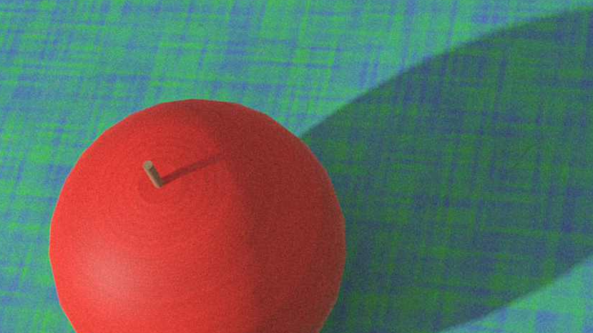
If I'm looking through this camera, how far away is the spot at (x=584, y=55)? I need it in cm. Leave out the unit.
49.4
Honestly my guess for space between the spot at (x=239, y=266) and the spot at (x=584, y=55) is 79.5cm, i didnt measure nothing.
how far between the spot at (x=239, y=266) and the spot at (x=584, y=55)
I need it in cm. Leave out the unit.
14.4
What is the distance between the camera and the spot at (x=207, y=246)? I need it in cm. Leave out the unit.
41
